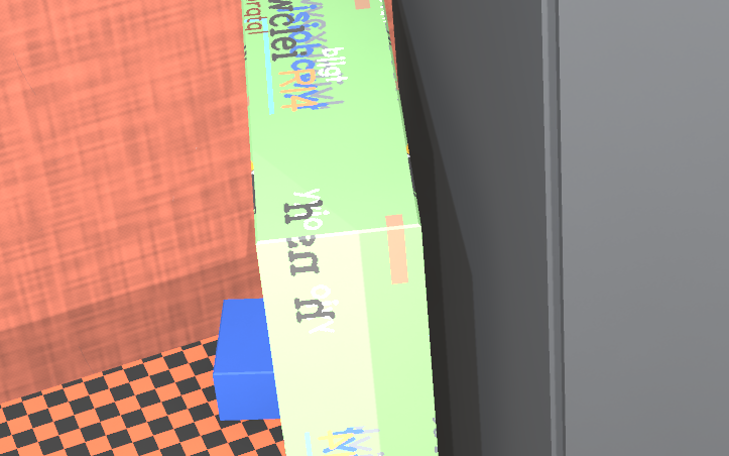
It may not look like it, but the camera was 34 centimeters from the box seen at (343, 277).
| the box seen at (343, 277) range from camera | 34 centimeters. |
